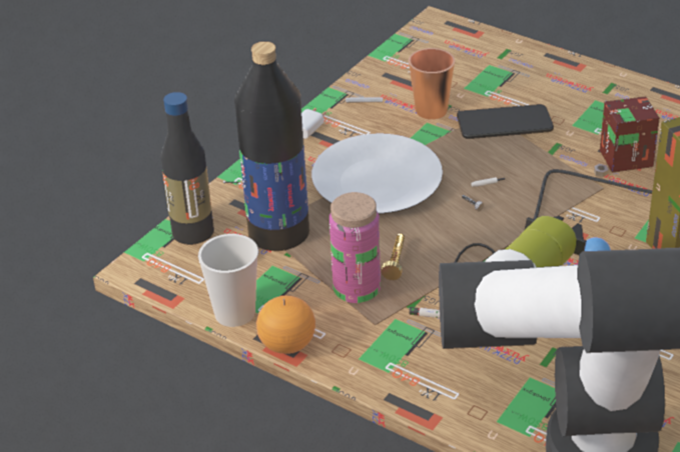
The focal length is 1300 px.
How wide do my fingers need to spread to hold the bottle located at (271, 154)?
0.09 m
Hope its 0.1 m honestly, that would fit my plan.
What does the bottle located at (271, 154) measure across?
0.09 m
